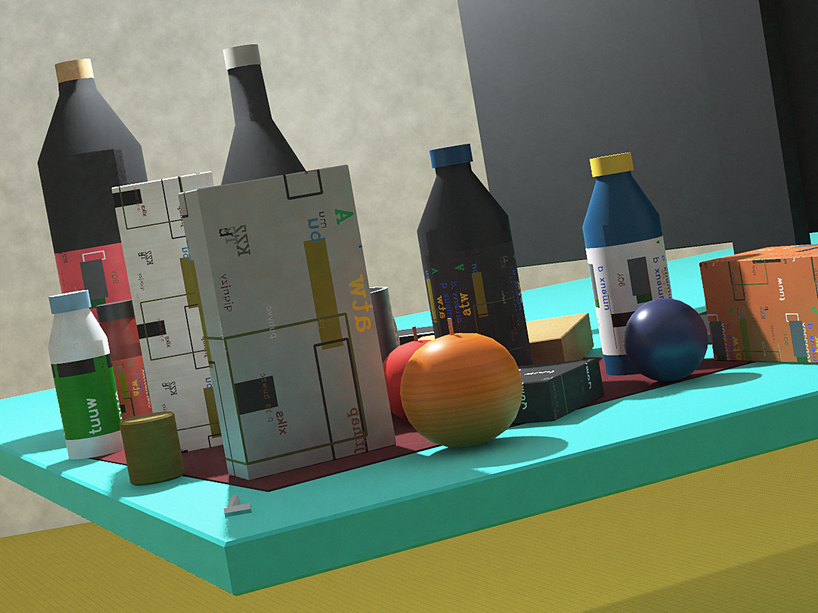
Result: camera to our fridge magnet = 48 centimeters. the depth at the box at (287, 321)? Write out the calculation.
Real size ≈ 18.0 cm
Endpoints: (262, 178), (314, 464)
Size in pixels = √((314 - 262)² + (464 - 178)²) = 291 px
Focal length ≈ 1660 px
Distance = focal length · real size / size in pixels = 1660 · 18.0 / 291 = 102.7 cm
